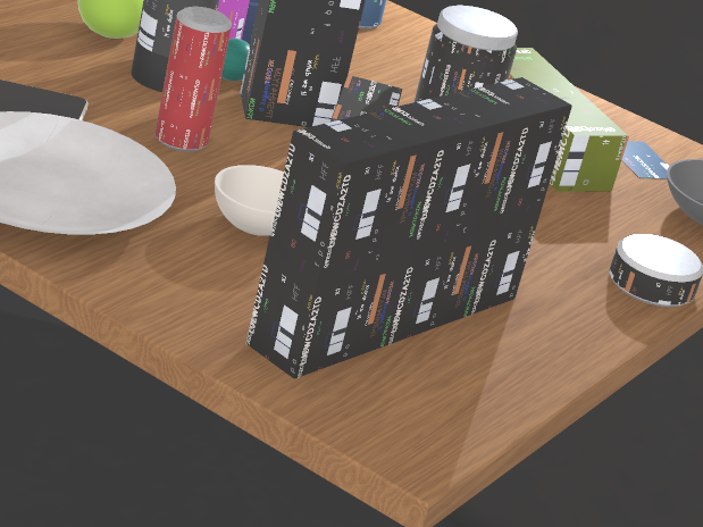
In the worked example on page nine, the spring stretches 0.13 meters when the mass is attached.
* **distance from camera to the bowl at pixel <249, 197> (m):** 1.79
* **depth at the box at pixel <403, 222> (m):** 1.56
